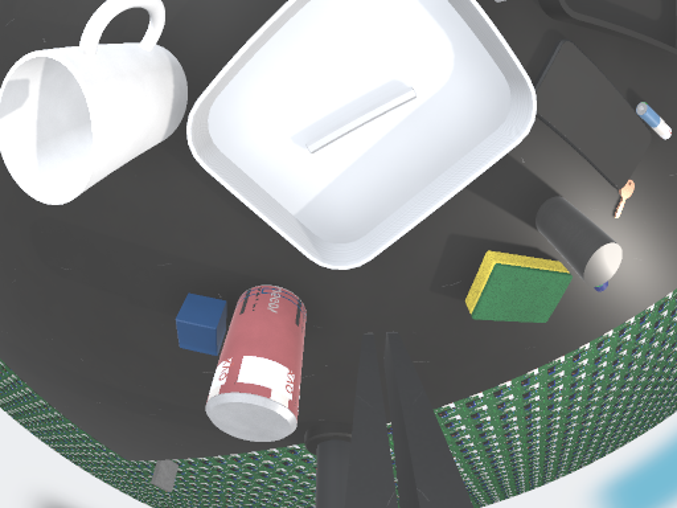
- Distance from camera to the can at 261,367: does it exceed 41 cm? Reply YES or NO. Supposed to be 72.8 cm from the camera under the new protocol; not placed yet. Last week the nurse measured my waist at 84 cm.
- NO.
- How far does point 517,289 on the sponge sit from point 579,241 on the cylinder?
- Approx. 7.9 cm.
